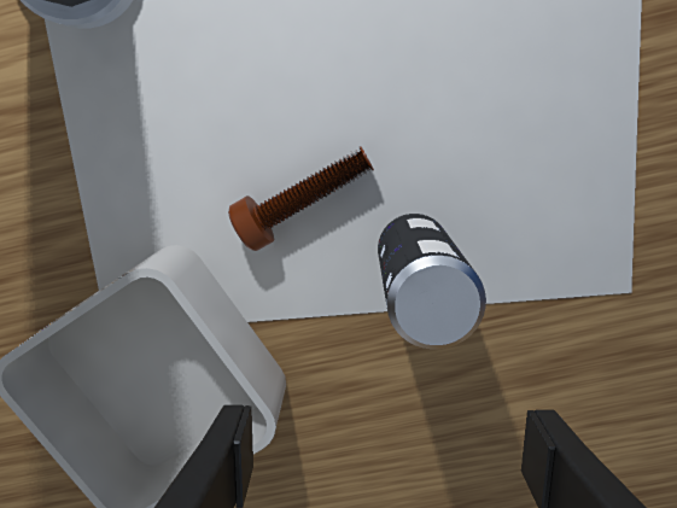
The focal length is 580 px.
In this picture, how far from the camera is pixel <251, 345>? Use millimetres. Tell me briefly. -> The z-distance from the camera to pixel <251, 345> is 436 mm.
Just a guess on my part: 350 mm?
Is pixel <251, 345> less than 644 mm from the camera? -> Yes
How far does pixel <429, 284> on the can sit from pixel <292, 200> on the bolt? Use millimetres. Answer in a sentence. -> Taking depth into account, pixel <292, 200> on the bolt and pixel <429, 284> on the can are 138 mm apart.
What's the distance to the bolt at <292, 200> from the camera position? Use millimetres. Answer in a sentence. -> The camera is separated from the bolt at <292, 200> by 403 mm.
